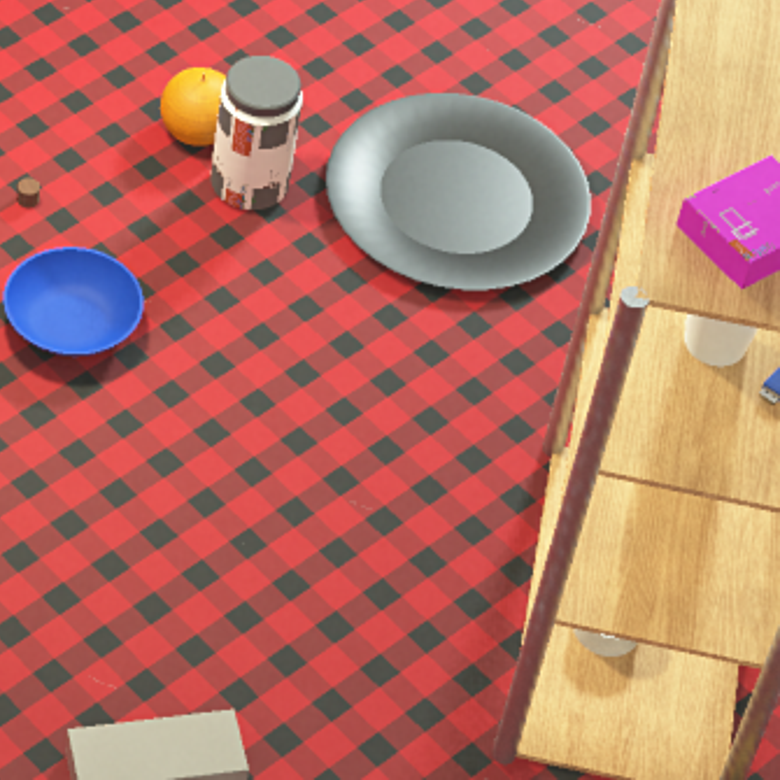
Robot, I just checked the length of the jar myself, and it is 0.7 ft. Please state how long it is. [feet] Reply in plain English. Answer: The overall length of the jar works out to 0.7 ft.
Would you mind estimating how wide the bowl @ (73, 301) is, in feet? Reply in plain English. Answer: The width of the bowl @ (73, 301) is 0.6 ft.
